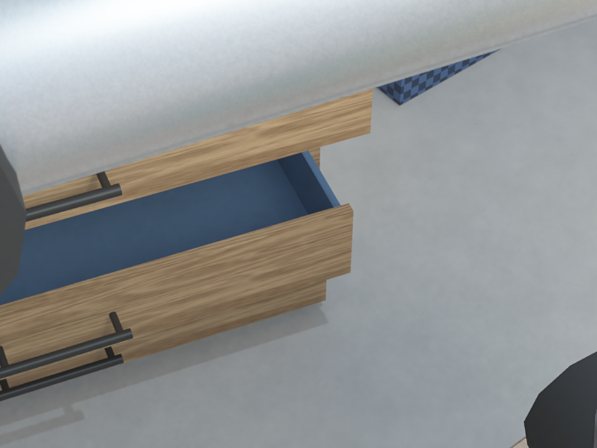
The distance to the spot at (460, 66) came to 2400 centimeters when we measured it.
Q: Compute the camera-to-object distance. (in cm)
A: That 2400 centimeters doesn't fit this picture. I'd estimate 194.3 centimeters.
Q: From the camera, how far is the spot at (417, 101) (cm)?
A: 191.5 centimeters.
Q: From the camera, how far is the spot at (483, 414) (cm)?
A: 157.1 centimeters.
